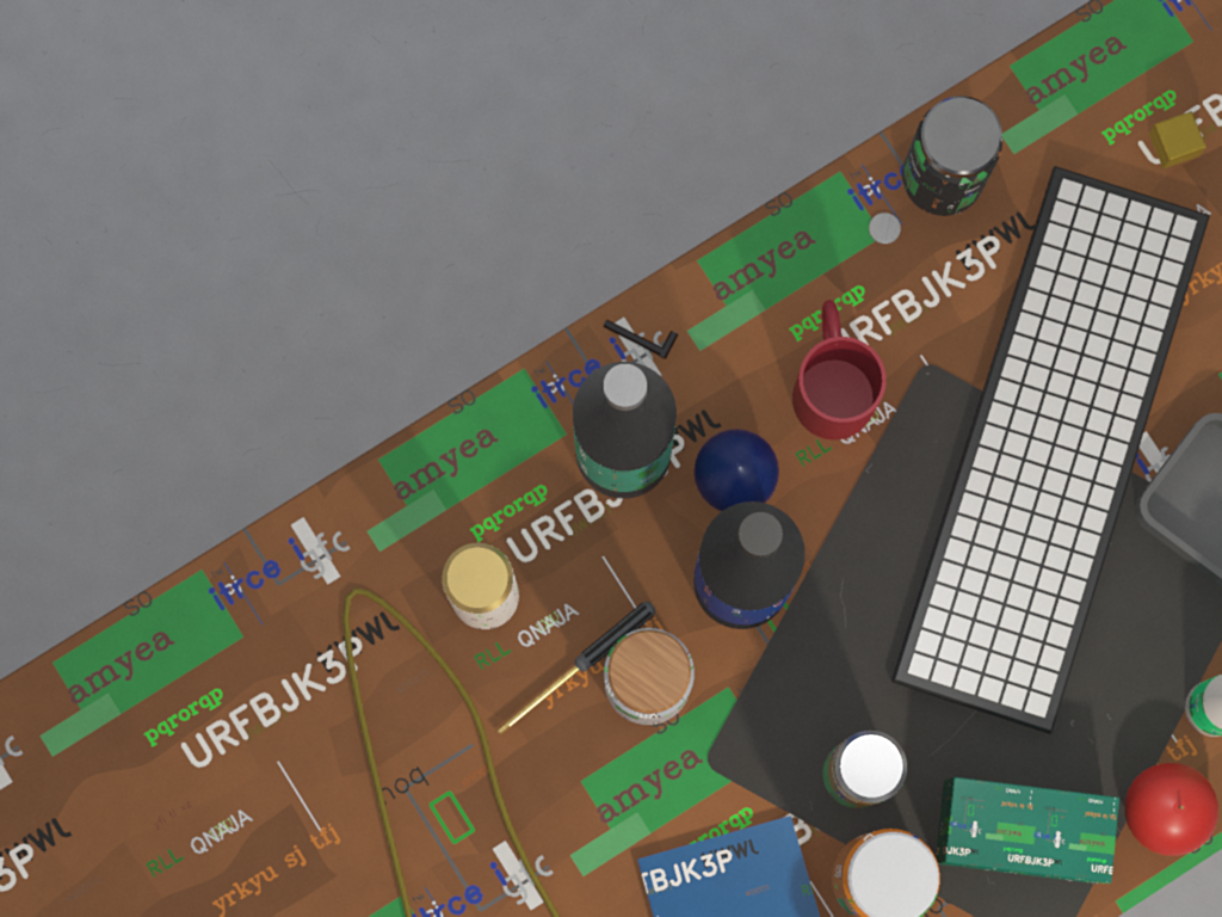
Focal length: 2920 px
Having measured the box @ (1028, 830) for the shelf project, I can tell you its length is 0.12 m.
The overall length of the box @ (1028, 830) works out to 0.12 m.
